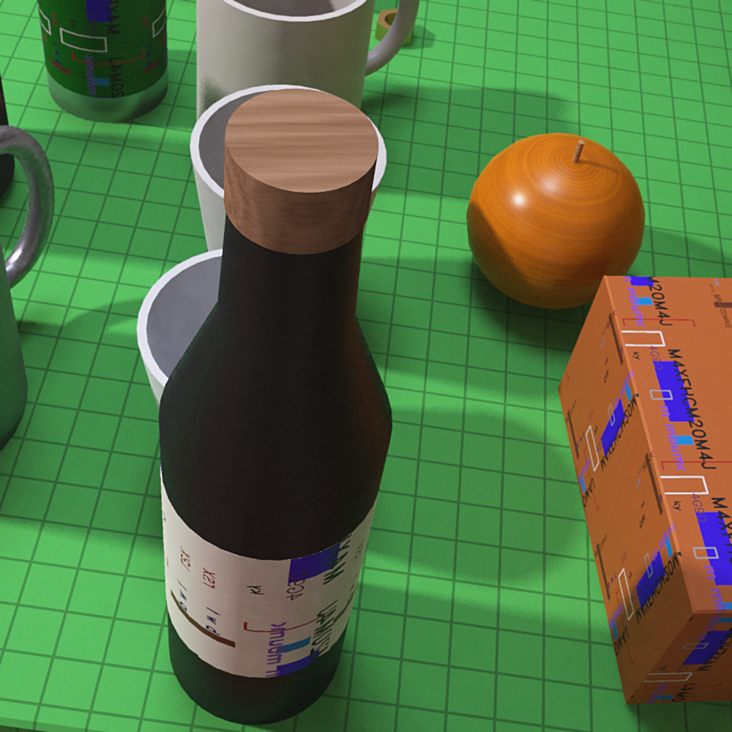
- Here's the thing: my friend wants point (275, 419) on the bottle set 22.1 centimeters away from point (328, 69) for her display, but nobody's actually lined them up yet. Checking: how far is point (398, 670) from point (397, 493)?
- ~7.2 centimeters
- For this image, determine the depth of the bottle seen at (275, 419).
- ~26.9 centimeters
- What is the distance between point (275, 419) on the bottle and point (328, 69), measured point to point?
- ~27.4 centimeters
